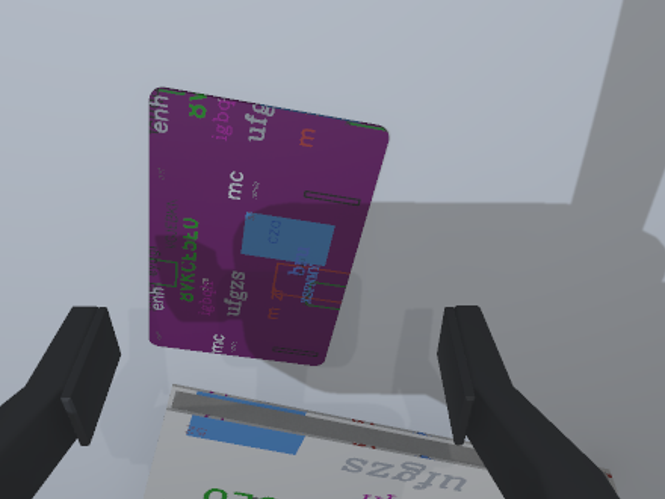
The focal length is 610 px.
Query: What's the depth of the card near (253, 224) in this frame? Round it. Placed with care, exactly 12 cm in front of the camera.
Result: 12 cm
